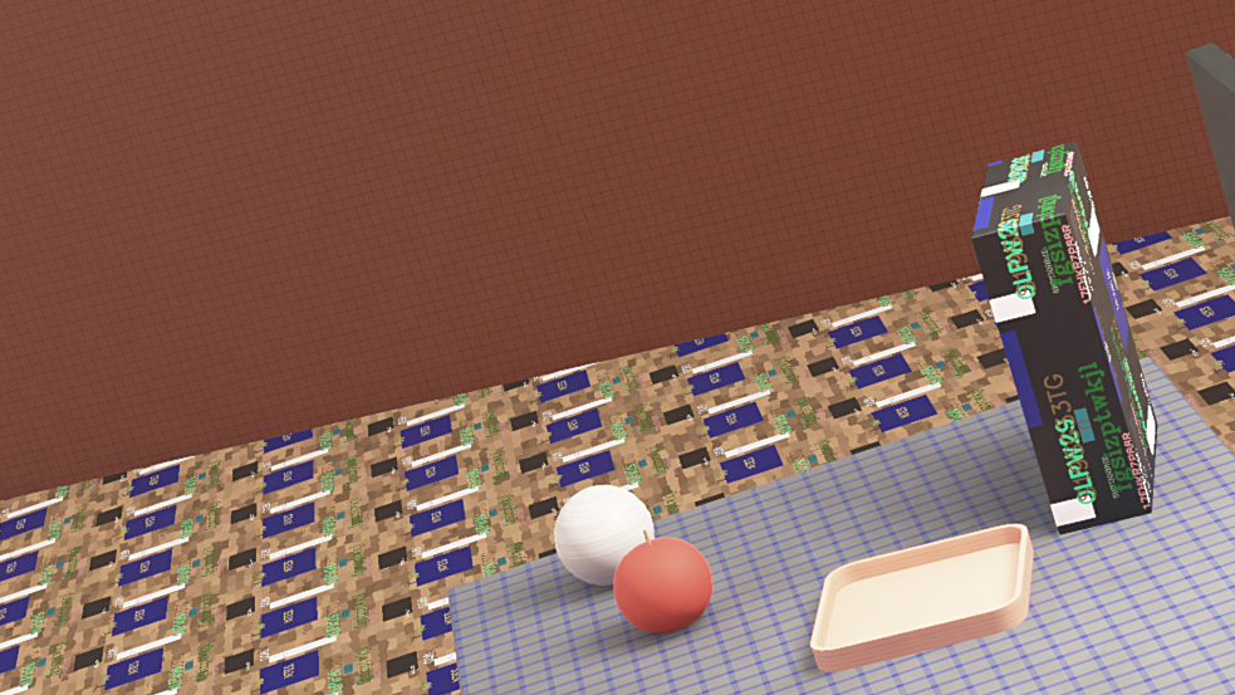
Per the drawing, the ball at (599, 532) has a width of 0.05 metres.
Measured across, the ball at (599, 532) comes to 0.05 metres.
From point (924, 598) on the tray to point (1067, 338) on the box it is 0.14 metres.
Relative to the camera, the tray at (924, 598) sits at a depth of 1.8 metres.
